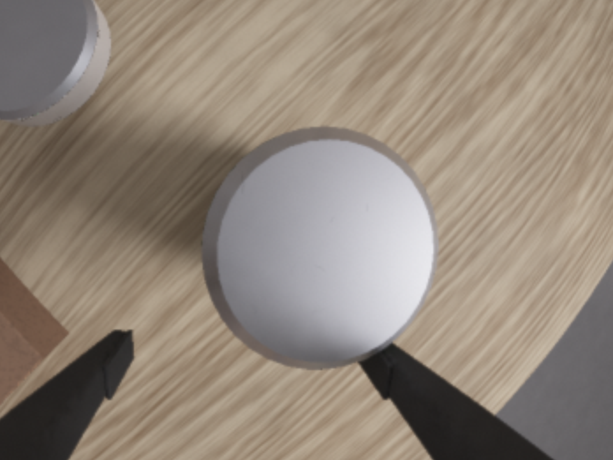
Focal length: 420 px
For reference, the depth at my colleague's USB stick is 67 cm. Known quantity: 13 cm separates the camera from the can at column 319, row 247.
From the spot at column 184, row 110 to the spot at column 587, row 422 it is 211.6 cm.
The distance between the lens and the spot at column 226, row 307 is 12.7 cm.
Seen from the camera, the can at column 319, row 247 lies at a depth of 13 cm.
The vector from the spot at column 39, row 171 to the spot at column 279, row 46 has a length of 18.9 cm.
